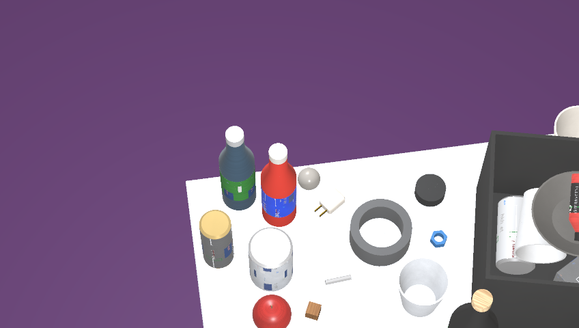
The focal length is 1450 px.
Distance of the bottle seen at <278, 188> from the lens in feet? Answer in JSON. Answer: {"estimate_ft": 7.8}
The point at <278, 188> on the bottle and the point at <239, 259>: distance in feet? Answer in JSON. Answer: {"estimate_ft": 0.6}
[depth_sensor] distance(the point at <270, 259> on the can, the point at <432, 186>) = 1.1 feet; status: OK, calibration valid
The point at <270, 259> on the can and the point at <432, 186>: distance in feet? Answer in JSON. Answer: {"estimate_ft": 1.1}
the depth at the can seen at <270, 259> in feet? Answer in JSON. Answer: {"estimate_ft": 7.7}
